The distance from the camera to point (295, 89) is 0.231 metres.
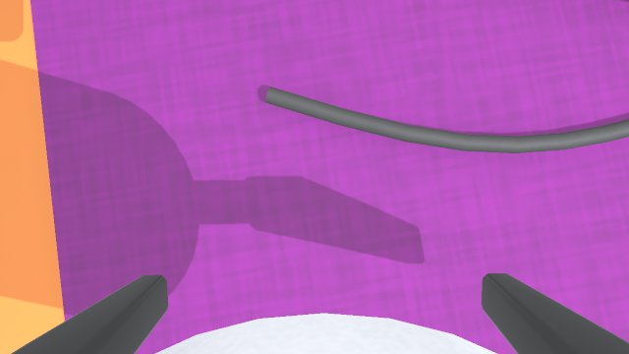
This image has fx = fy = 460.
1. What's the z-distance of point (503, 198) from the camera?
0.223 metres
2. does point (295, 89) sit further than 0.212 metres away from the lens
yes
